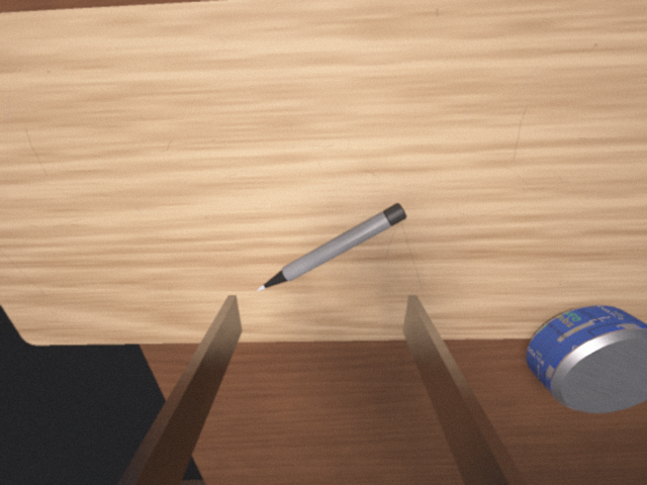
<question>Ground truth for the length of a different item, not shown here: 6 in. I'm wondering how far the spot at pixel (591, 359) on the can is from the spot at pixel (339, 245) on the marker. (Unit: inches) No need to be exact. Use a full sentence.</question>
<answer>The Euclidean distance from the spot at pixel (339, 245) on the marker to the spot at pixel (591, 359) on the can measures 8 in.</answer>
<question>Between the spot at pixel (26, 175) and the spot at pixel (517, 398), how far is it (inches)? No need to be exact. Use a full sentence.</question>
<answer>Between the spot at pixel (517, 398) and the spot at pixel (26, 175), the distance is 17 in.</answer>
